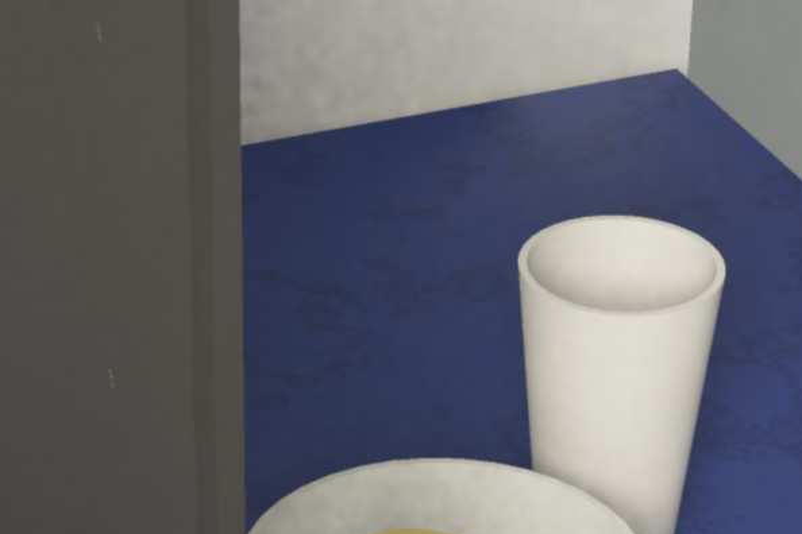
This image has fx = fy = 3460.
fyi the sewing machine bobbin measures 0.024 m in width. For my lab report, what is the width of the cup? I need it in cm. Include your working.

Distance from the camera ≈ 125.9 cm
Edges: (525, 365), (700, 399)
Apparent span = sqrt((700 - 525)^2 + (399 - 365)^2) = 178 px
Physical span = distance from the camera * apparent span / focal length = 125.9 * 178 / 3460 = 6.5 cm
